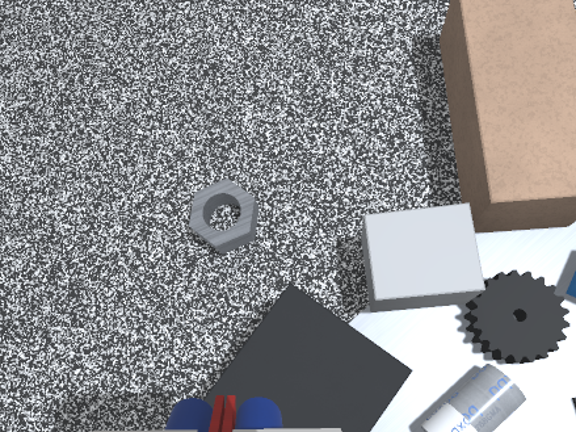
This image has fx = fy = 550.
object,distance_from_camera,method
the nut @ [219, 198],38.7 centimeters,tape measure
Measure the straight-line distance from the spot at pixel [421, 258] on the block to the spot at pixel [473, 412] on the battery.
9.3 centimeters

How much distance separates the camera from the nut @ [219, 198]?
38.7 centimeters

